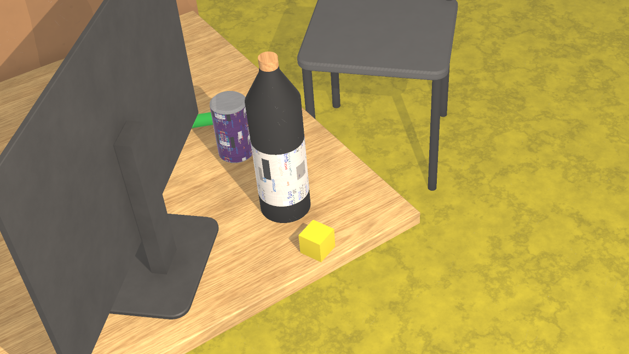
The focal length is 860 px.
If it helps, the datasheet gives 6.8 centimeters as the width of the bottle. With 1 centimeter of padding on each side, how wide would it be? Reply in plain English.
That comes to 8.8 centimeters.
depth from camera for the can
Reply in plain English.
122.6 centimeters.
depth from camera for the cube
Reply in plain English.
The depth is 111.9 centimeters.
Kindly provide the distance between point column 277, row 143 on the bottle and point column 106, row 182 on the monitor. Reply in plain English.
22.6 centimeters
